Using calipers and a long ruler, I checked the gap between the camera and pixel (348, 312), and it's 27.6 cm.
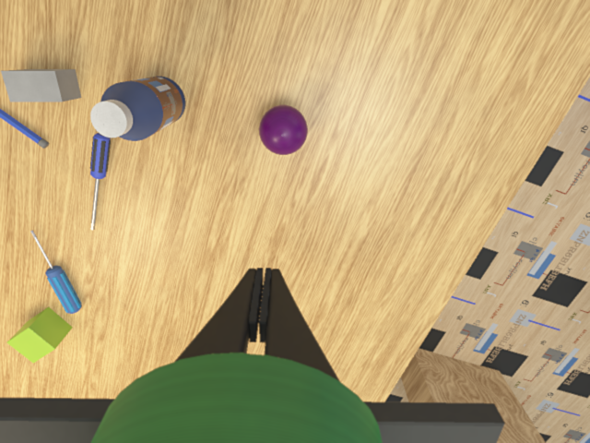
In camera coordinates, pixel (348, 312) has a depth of 27.6 cm.
